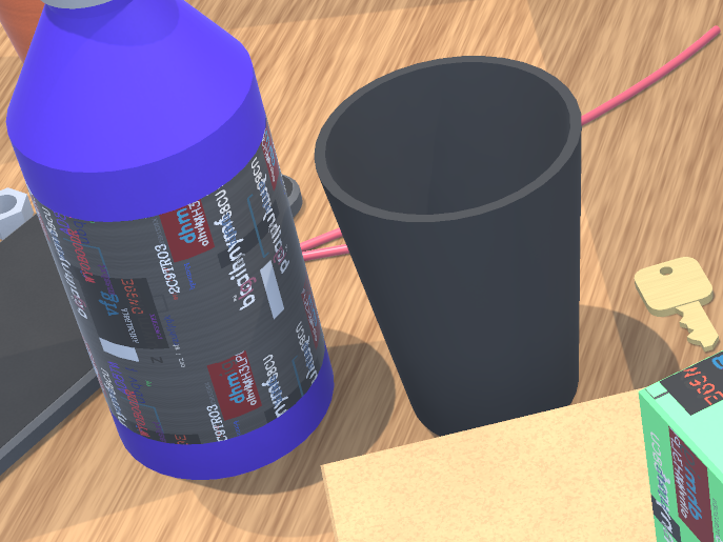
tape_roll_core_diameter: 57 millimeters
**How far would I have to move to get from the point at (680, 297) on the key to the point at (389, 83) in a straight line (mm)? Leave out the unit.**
115

